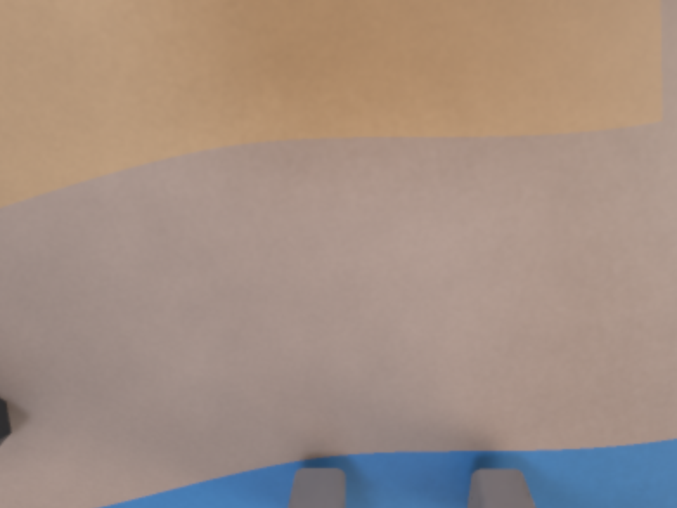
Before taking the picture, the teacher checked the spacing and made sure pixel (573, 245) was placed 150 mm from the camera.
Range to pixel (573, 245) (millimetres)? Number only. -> 150
